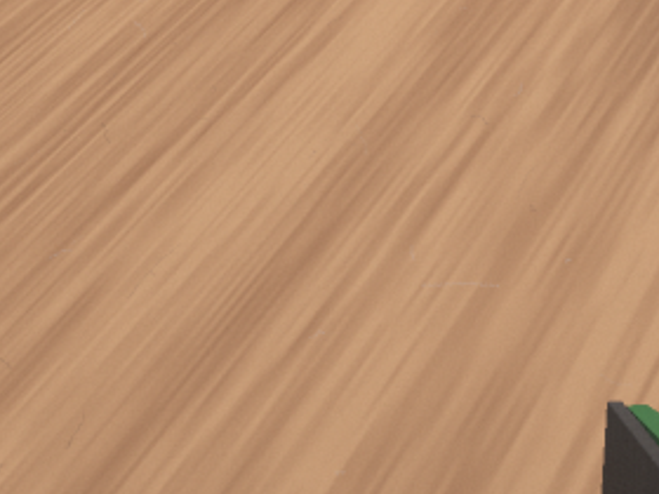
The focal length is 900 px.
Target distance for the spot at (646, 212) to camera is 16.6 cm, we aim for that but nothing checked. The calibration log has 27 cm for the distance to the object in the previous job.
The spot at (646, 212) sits 19.8 cm from the camera.
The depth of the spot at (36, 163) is 25.3 cm.
